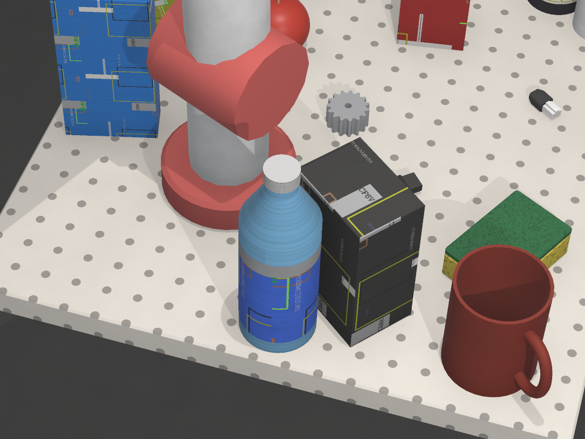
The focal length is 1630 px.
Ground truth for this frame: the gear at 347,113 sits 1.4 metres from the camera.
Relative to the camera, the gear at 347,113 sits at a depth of 1.4 metres.
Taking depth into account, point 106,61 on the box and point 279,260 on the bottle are 0.27 metres apart.
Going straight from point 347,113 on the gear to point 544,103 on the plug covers 0.17 metres.
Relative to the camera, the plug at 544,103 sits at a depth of 1.43 metres.
